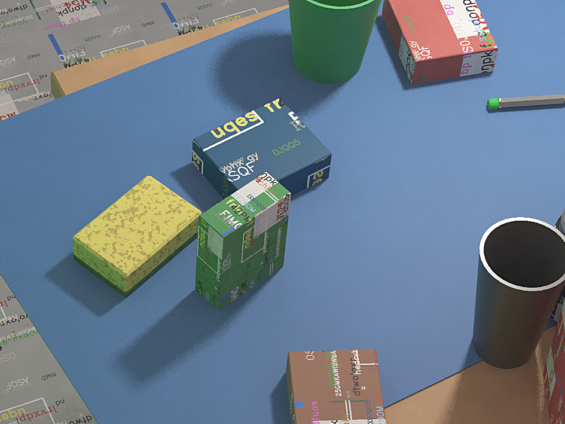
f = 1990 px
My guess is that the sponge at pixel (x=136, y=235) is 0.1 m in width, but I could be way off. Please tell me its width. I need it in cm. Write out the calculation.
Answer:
Depth ≈ 160.0 cm
Opposite edges: (111, 205), (163, 265)
Apparent span = sqrt((163 - 111)^2 + (265 - 205)^2) = 79 px
Real span = depth * apparent span / focal length = 160.0 * 79 / 1990 = 6.4 cm
